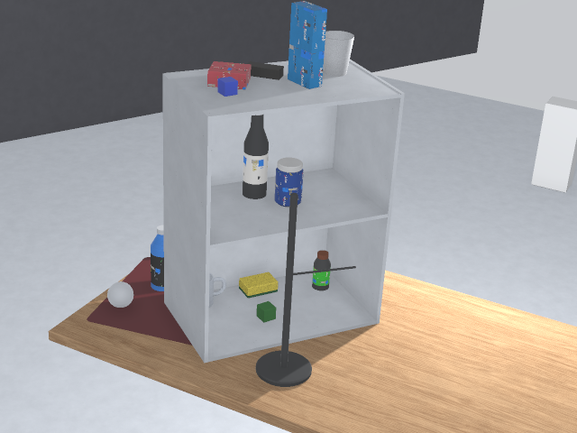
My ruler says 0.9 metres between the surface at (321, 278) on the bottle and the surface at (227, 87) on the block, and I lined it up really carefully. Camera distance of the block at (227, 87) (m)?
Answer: 2.85 metres
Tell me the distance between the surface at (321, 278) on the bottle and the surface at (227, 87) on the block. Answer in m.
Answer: 0.9 metres
